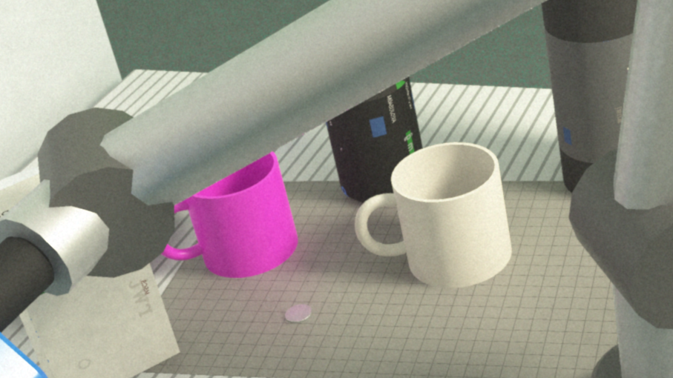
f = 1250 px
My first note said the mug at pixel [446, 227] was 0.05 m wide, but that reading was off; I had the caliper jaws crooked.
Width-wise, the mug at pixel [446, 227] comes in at 0.12 m.
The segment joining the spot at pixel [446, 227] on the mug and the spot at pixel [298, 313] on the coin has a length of 0.14 m.
